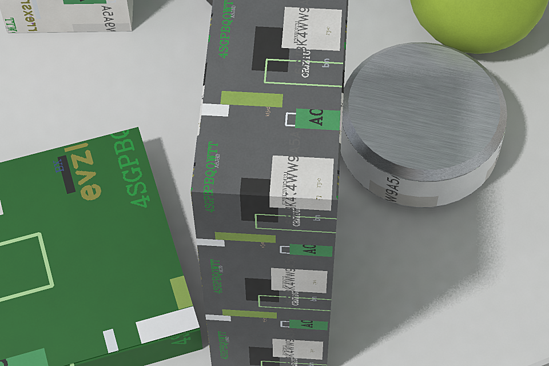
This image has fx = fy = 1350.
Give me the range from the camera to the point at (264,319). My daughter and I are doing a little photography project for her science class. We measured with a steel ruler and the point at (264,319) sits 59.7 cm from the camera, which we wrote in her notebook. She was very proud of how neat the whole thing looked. 59.7 cm
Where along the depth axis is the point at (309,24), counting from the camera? 54.2 cm
